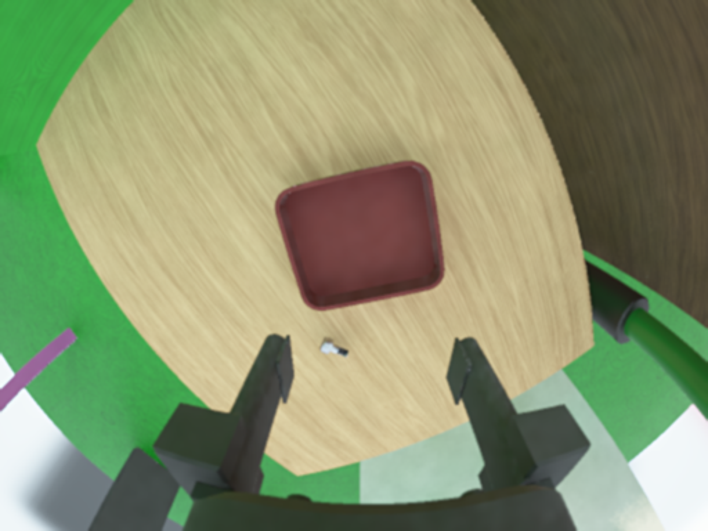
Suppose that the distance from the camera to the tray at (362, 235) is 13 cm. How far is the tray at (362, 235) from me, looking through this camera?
It's 13 cm away.

